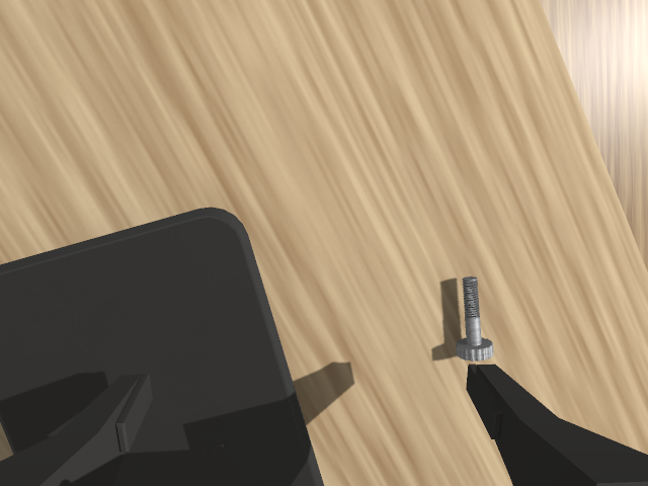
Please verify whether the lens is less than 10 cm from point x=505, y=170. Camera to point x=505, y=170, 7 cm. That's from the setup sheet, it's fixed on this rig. yes
